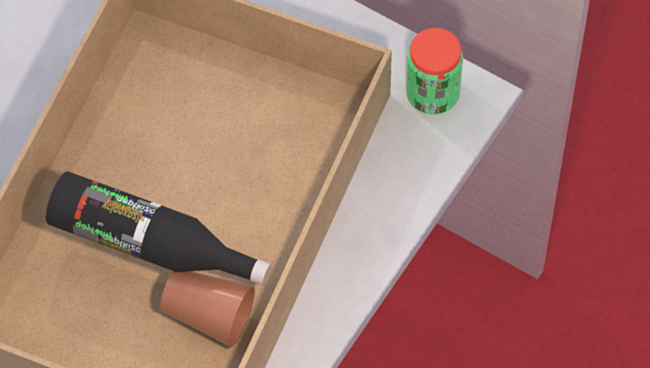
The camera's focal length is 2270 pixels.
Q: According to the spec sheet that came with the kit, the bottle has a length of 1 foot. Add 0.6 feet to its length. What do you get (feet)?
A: 1.6 feet
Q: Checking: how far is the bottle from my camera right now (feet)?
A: roughly 9.6 feet
